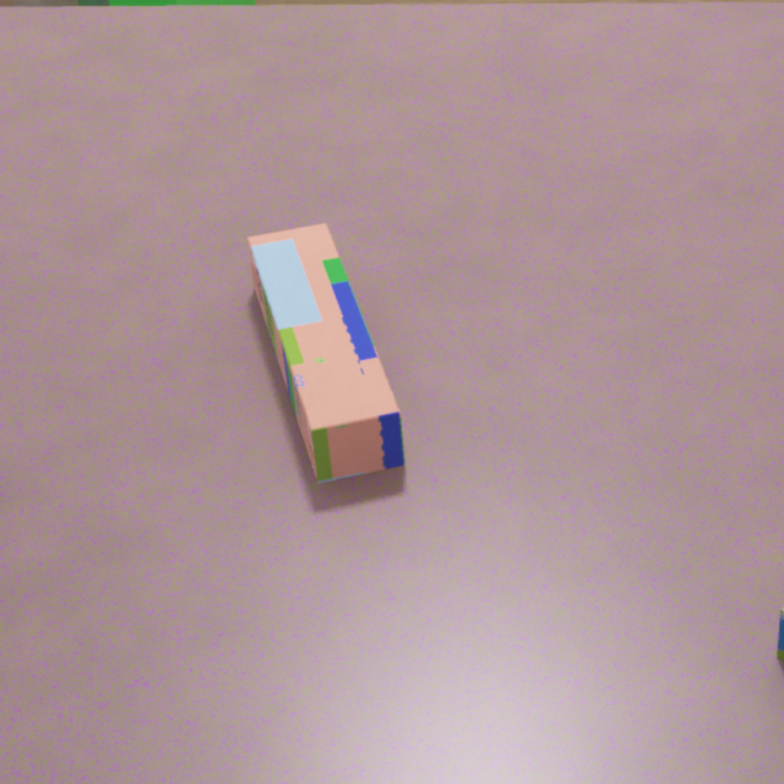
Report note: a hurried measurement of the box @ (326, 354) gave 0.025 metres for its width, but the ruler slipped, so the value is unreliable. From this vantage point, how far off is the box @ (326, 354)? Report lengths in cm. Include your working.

True span ≈ 5.3 cm
Endpoints: (281, 366), (370, 336)
Span in pixels = √((370 − 281)² + (366 − 336)²) = 94 px
Focal length ≈ 2000 px
Depth = focal length × true span ÷ span in pixels = 2000 × 5.3 ÷ 94 = 112.8 cm
